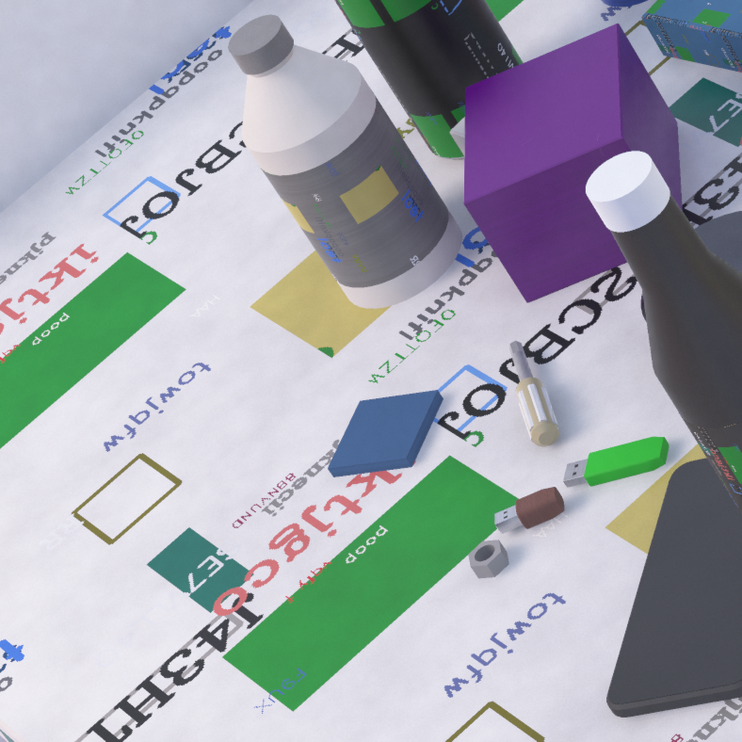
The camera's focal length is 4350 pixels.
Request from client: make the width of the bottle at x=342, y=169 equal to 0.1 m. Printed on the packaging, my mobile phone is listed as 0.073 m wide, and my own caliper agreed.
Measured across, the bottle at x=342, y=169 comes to 0.07 m.
